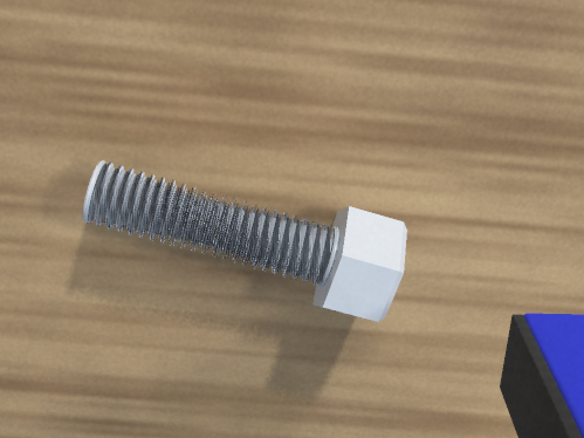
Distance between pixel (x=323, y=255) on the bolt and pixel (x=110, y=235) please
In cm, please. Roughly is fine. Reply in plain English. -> It's about 4 cm.
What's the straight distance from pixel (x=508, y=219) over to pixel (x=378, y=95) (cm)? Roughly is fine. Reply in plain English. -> Around 4 cm, point to point.
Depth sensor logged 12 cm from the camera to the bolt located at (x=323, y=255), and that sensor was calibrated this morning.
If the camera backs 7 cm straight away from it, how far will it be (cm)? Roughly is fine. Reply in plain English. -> It works out to 19 cm.
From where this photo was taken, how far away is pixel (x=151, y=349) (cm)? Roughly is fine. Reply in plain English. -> Depth: 14 cm.
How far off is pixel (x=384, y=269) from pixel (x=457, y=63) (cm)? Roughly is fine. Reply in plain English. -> I get 4 cm.
